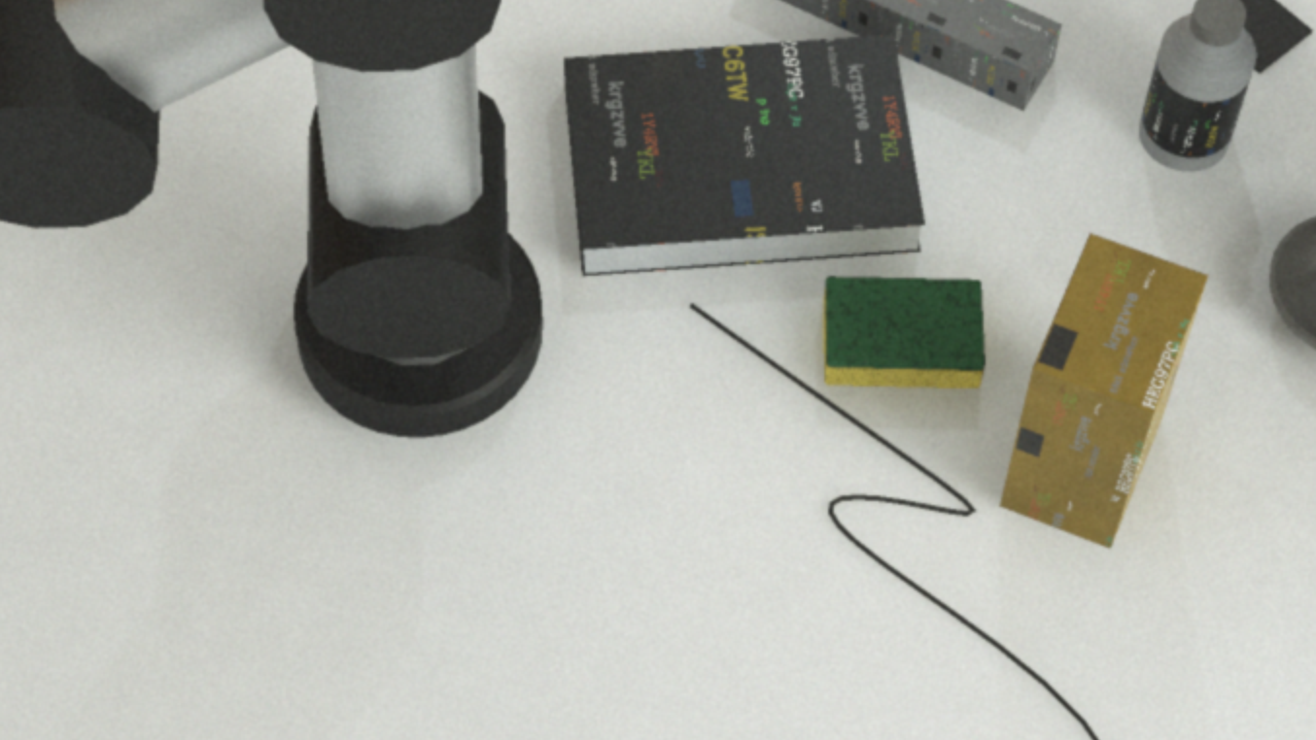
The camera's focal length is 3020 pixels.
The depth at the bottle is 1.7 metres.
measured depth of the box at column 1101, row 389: 1.5 metres
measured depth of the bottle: 1.7 metres
